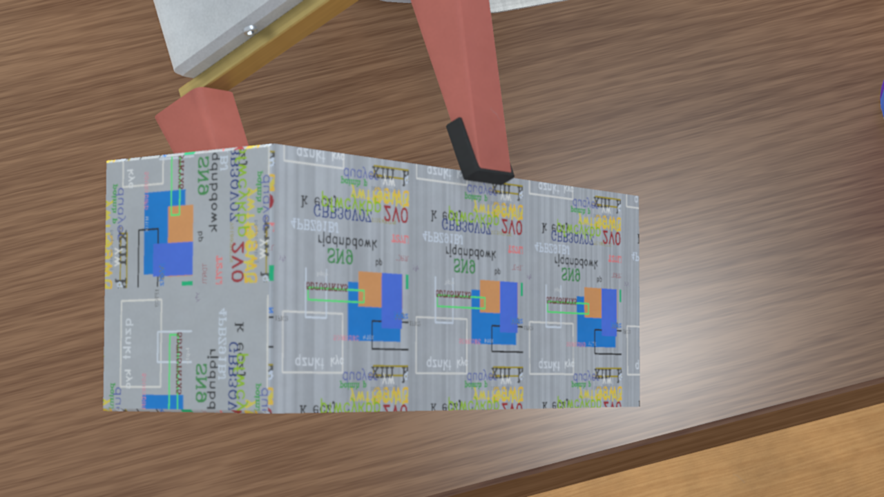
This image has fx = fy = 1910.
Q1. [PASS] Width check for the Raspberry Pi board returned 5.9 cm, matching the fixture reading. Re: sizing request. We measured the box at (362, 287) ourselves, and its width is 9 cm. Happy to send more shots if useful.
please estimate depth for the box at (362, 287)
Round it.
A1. The depth is 67 cm.

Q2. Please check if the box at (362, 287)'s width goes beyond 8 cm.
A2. Yep.

